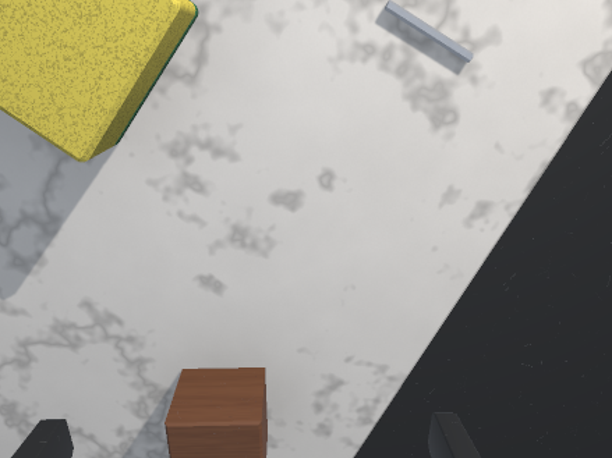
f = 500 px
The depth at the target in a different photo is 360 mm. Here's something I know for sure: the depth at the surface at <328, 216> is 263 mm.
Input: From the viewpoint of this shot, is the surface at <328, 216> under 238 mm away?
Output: no
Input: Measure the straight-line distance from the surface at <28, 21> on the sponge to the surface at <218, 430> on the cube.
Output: 198 mm
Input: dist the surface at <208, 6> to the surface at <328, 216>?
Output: 114 mm
